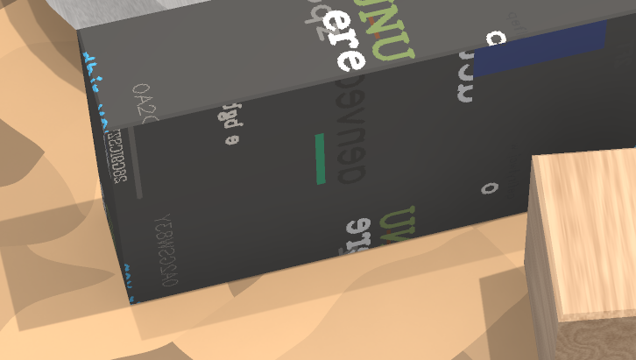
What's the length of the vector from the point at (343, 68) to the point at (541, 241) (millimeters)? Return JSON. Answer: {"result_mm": 74}
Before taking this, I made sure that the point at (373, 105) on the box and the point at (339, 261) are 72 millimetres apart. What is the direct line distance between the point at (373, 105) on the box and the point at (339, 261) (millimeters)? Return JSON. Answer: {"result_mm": 72}
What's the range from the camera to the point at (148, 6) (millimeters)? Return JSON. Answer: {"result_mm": 828}
